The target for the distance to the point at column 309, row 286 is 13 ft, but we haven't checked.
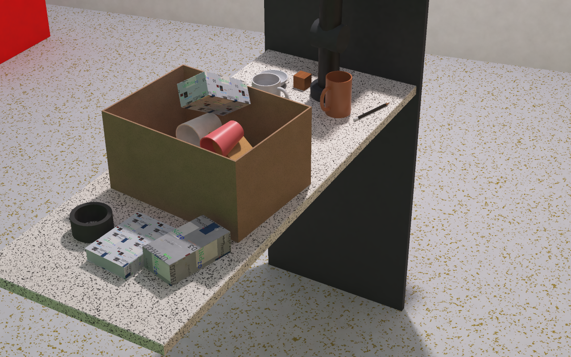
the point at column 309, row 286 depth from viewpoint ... 11 ft.
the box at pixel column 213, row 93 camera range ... 8 ft.
